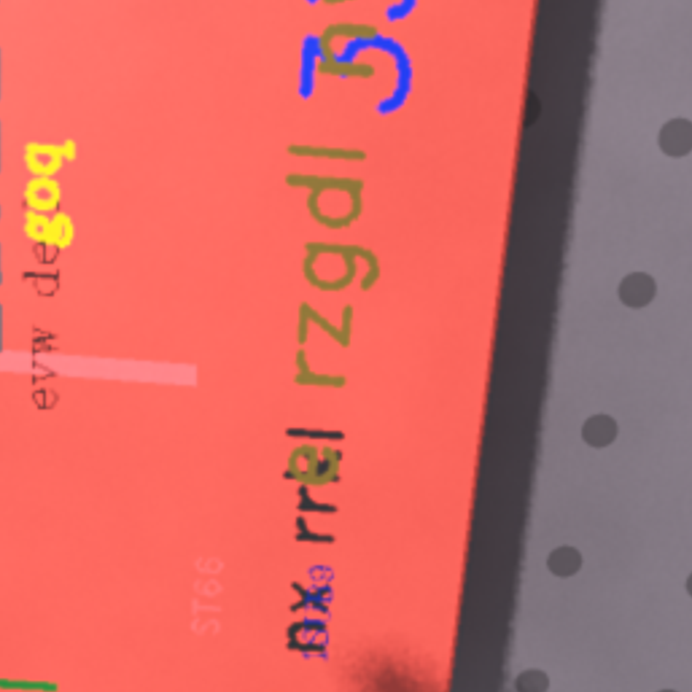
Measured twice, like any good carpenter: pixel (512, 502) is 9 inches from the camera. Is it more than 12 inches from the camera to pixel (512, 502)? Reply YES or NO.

NO

